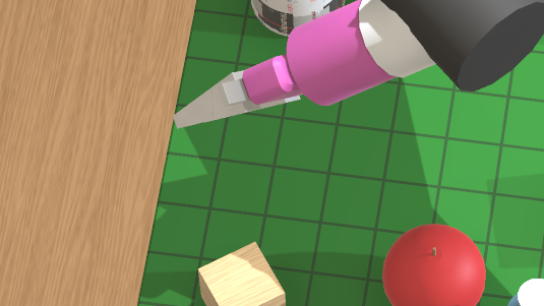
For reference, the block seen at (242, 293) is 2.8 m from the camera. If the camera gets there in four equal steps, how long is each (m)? 0.7 m
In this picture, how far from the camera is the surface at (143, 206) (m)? 3.85 m
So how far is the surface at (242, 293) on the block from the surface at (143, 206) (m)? 1.06 m
